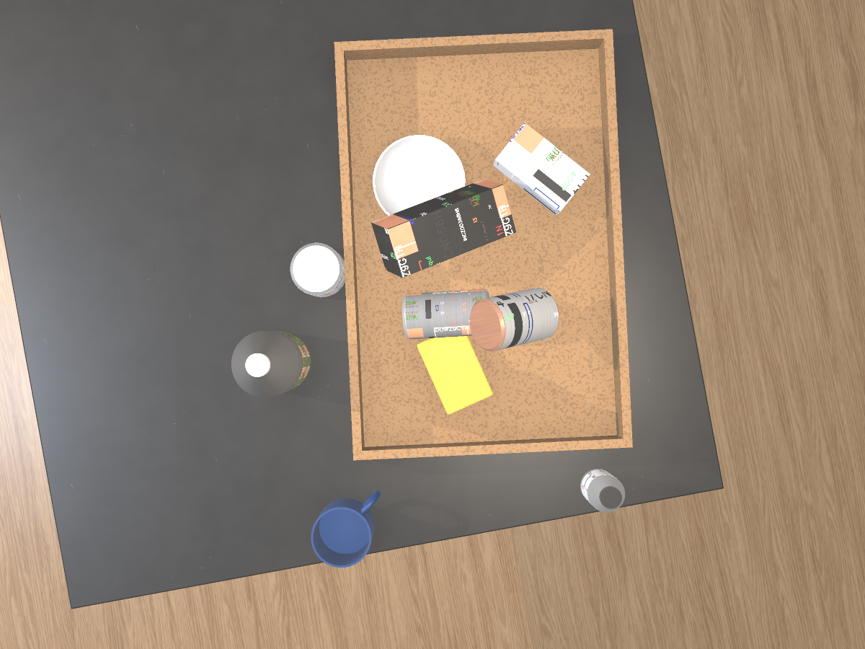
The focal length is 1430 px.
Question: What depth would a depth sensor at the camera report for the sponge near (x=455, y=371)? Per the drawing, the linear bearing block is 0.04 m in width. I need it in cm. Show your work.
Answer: Physical size ≈ 7.3 cm
Edge pixels: (432, 379), (477, 359)
Size in the image = √((477 − 432)² + (379 − 359)²) = 49 px
Distance from the camera = focal length × physical size / size in the image = 1430 × 7.3 / 49 = 213.0 cm
